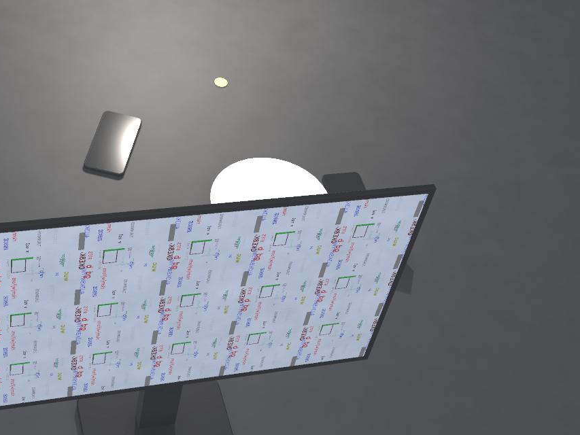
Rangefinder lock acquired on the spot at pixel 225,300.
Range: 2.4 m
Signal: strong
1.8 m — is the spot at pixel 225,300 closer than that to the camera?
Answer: no
